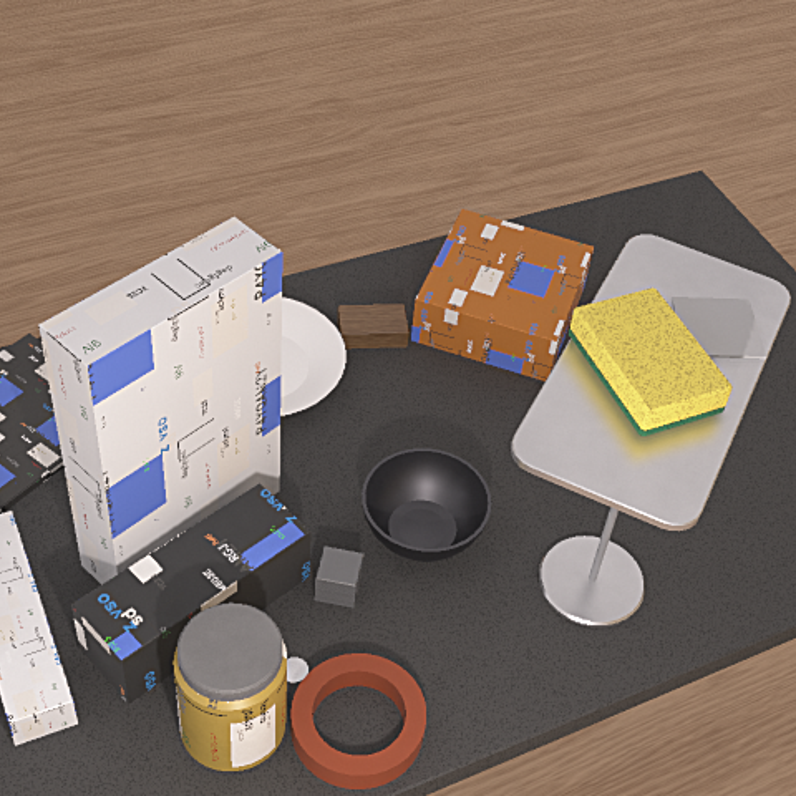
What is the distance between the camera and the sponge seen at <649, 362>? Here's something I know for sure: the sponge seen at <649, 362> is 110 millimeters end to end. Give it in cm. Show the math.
Actual size: about 11.0 cm (given)
Opposite edges: (608, 301), (692, 420)
Apparent size = sqrt((692 - 608)^2 + (420 - 301)^2) = 146 px
Focal length: about 1320 px
Distance = focal length * actual size / apparent size = 1320 * 11.0 / 146 = 99.5 cm
